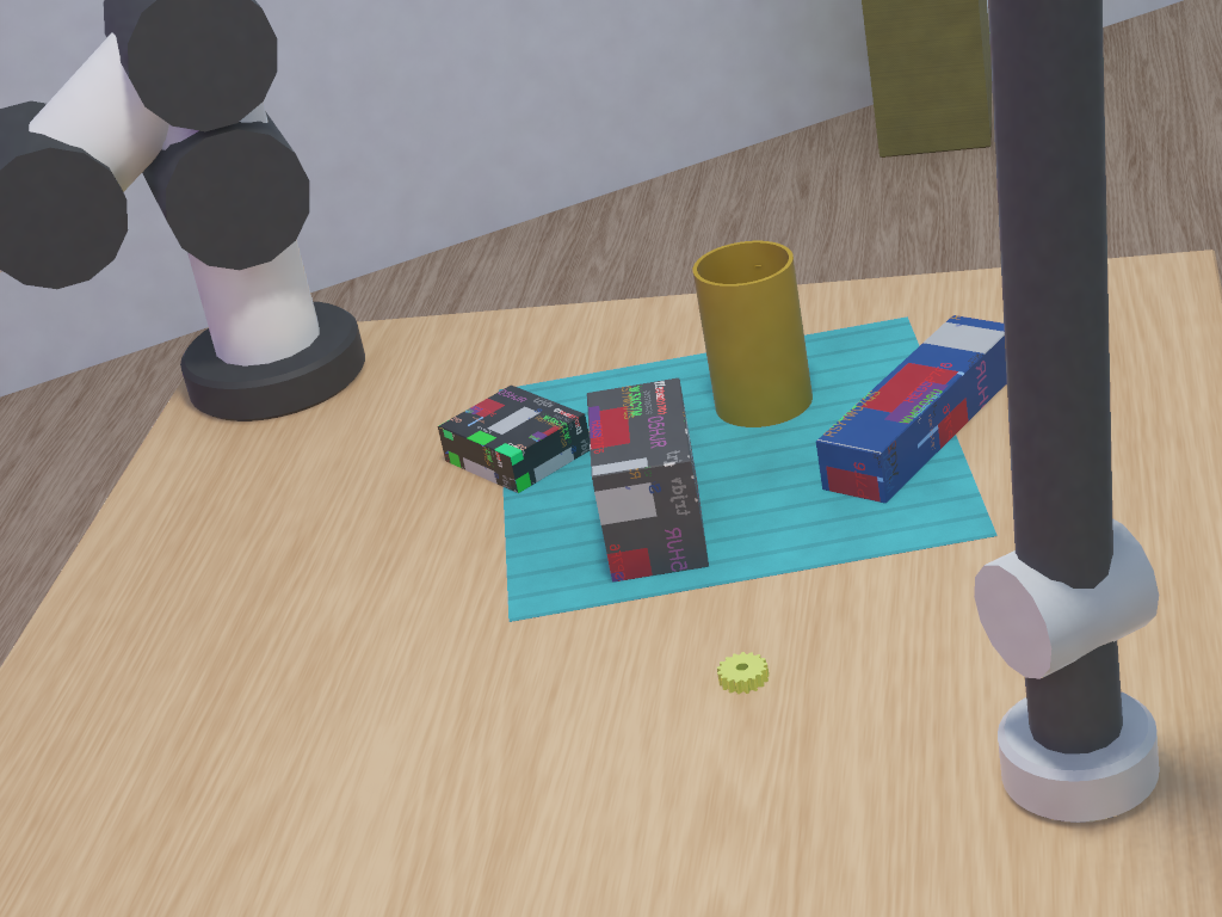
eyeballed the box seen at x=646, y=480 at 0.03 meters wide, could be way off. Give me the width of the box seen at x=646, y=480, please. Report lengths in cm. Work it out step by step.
Depth ≈ 143.5 cm
Endpoints: (595, 488), (695, 471)
Size in the image = √((695 - 595)² + (488 - 471)²) = 101 px
Focal length ≈ 2270 px
Real size = depth · size in the image / focal length = 143.5 · 101 / 2270 = 6.4 cm
